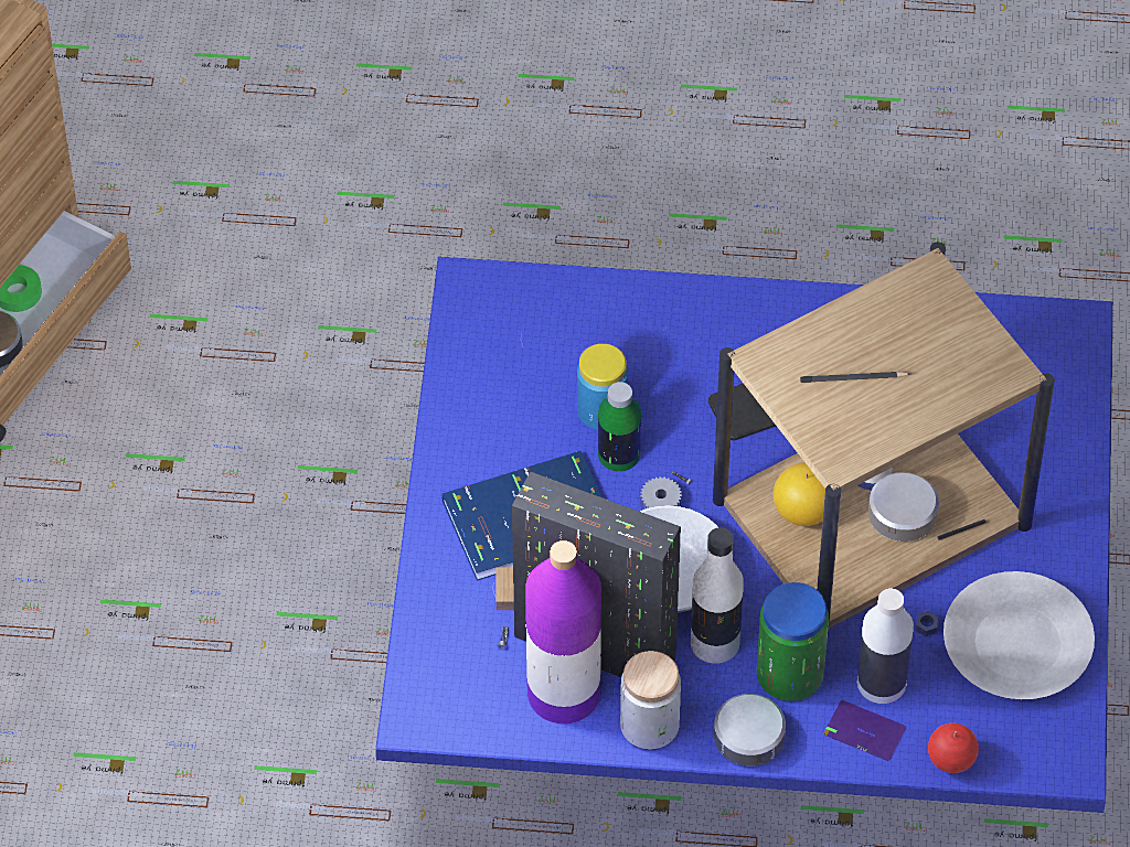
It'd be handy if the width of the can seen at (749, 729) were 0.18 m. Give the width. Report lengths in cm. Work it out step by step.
Distance from the camera ≈ 511.4 cm
Edge pixels: (714, 730), (785, 730)
Size in the image = 785 - 714 = 71 px
Focal length ≈ 4310 px
True size = distance from the camera · size in the image / focal length = 511.4 · 71 / 4310 = 8.4 cm
